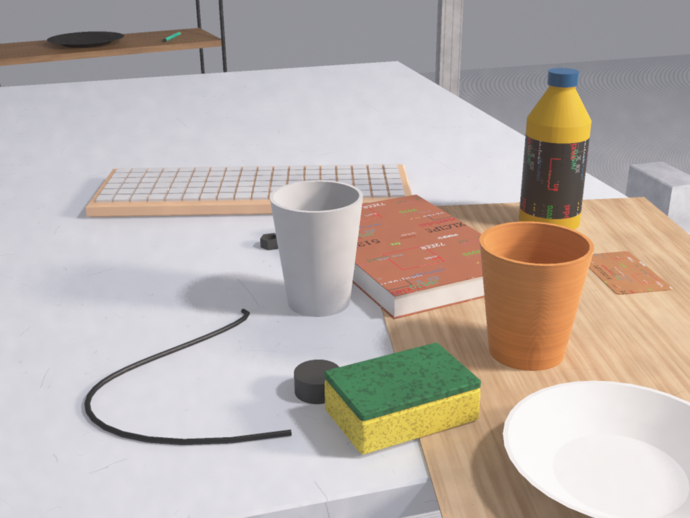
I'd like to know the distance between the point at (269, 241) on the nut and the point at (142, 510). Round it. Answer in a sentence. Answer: Measured in 3D, the distance from the point at (269, 241) on the nut to the point at (142, 510) is 38 cm.
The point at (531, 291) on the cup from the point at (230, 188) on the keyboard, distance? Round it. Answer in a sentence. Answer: In the real scene, the point at (531, 291) on the cup and the point at (230, 188) on the keyboard are separated by 46 cm, point to point.
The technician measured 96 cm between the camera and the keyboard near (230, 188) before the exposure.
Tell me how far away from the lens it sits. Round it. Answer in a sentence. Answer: The camera is separated from the keyboard near (230, 188) by 96 cm.
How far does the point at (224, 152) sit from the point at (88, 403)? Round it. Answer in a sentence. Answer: The direct distance between the point at (88, 403) and the point at (224, 152) works out to 60 cm.
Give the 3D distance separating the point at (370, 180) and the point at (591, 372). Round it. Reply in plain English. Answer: Straight-line distance, the point at (370, 180) to the point at (591, 372): 42 cm.
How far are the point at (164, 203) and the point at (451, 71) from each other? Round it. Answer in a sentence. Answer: The point at (164, 203) and the point at (451, 71) are 280 cm apart.
